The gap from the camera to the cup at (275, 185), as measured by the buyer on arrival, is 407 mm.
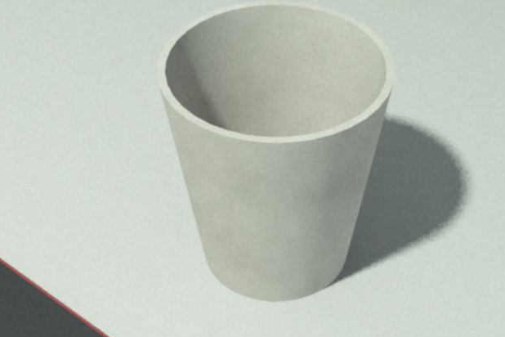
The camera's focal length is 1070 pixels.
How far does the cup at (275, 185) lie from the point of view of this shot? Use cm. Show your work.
Depth = 40.7 cm (your figure)
So the depth is 40.7 cm.
